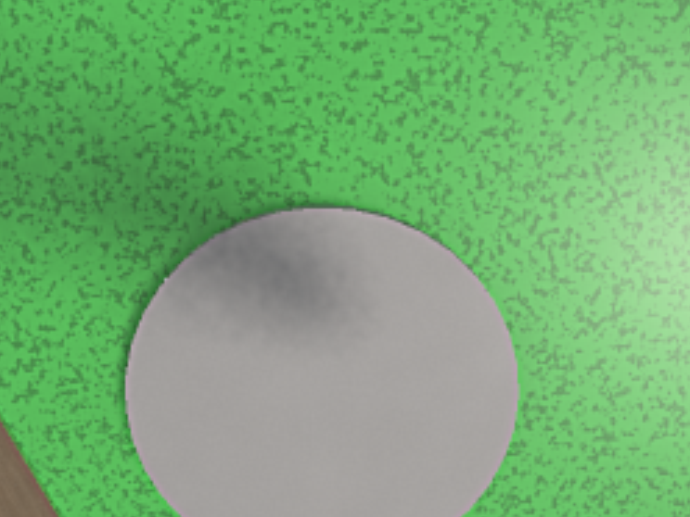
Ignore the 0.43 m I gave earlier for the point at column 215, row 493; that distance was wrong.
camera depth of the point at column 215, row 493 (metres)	0.211
